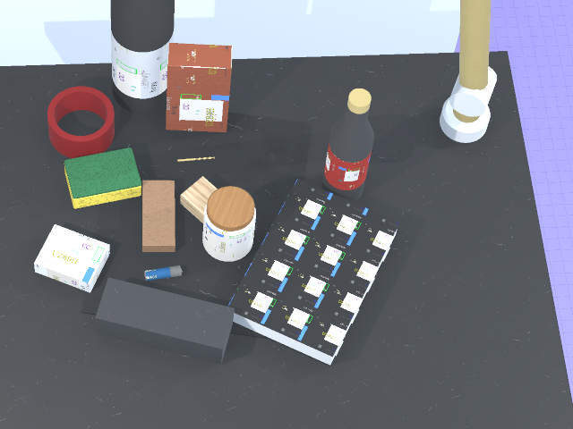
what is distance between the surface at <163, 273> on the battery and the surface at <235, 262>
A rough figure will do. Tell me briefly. Approximately 0.1 m.
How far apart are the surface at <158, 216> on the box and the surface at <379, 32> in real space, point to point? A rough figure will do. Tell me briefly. It's about 0.8 m.
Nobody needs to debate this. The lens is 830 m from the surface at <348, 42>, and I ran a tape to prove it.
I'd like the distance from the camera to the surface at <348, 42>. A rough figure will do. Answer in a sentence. Roughly 3 m. The 830 m figure must have the wrong number or unit.
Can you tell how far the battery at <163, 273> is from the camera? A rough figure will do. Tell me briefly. 2.4 m, roughly.
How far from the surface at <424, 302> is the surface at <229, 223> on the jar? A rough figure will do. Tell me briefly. It's about 0.3 m.
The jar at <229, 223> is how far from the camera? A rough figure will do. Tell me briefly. The jar at <229, 223> sits about 2.3 m away.
